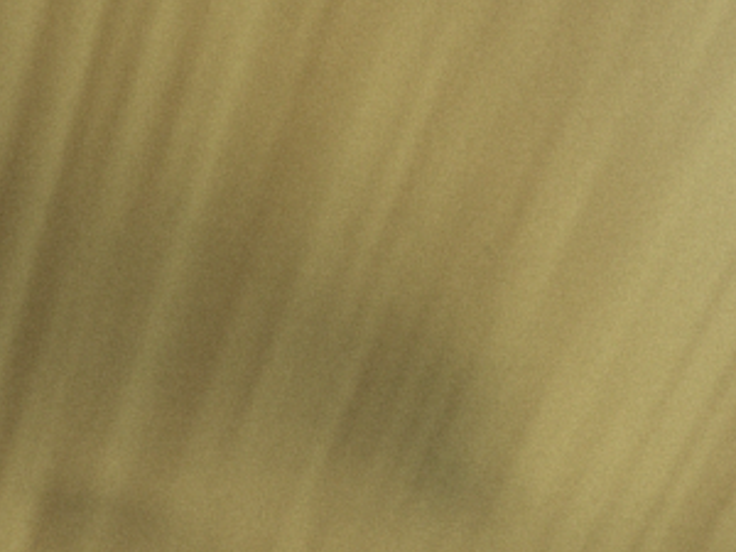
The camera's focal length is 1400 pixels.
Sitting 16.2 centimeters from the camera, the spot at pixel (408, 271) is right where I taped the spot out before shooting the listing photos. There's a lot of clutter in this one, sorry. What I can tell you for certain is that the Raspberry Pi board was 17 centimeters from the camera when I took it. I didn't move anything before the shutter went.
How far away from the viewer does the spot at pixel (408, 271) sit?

16.2 centimeters.

